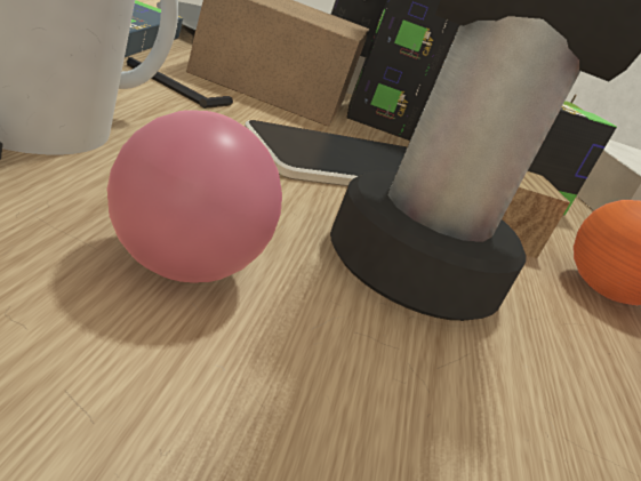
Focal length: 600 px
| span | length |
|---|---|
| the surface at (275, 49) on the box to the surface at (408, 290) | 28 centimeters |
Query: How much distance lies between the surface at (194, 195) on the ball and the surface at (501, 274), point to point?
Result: 14.9 centimeters
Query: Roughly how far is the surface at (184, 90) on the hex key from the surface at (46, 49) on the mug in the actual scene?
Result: 17.5 centimeters
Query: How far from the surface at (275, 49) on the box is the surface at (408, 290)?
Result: 28 centimeters
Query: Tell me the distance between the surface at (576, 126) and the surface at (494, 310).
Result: 22.9 centimeters
